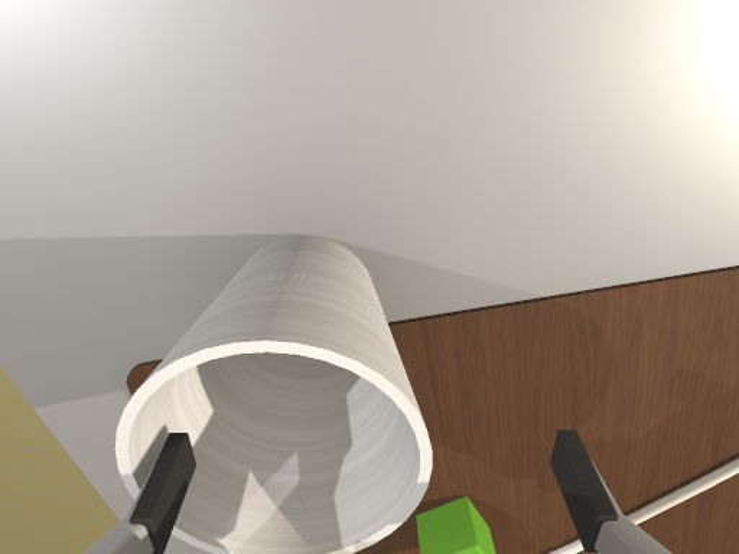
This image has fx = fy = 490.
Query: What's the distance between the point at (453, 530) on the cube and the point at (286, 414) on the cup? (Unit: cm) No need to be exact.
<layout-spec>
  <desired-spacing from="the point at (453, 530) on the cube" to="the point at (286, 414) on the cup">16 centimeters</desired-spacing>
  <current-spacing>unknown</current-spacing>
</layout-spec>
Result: 12 centimeters.
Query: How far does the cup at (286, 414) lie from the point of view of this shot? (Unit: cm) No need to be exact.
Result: 18 centimeters.
